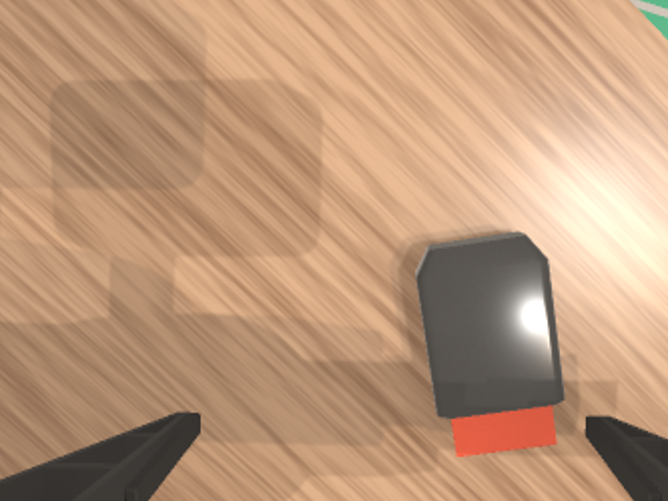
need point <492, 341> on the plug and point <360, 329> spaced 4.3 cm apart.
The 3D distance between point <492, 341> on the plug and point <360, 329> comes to 3.4 cm.
